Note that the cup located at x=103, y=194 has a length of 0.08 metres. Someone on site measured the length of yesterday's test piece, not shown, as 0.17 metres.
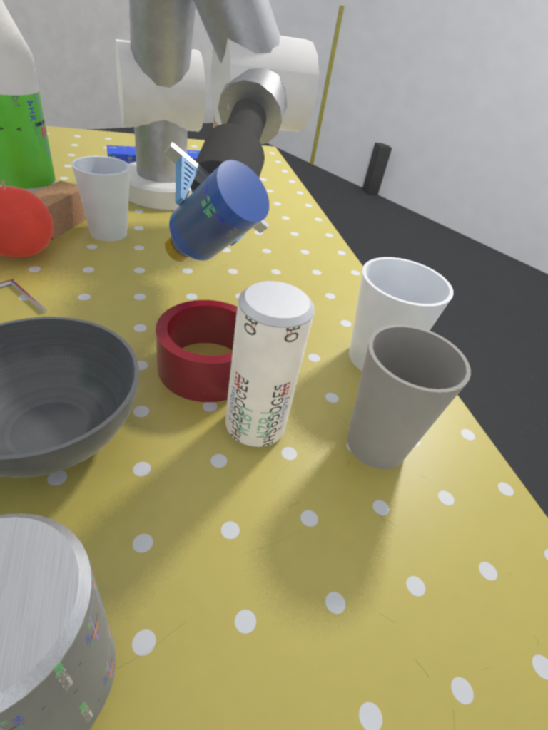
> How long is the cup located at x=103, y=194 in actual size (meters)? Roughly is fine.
It's 0.08 metres long.
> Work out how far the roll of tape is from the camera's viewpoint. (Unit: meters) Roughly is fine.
The camera is 0.27 metres from the roll of tape.
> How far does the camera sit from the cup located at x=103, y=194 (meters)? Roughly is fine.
The depth is 0.4 metres.
